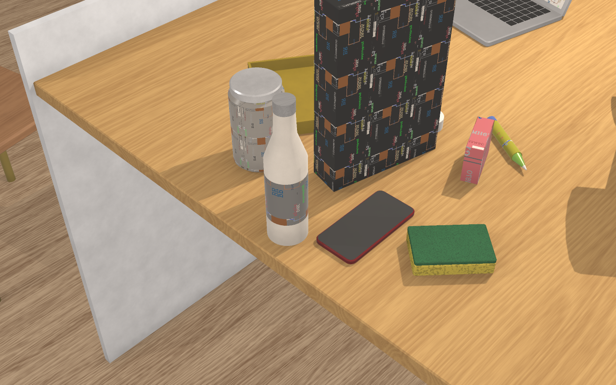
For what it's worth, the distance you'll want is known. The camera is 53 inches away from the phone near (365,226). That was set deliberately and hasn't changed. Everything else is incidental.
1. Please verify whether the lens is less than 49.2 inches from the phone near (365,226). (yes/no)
no
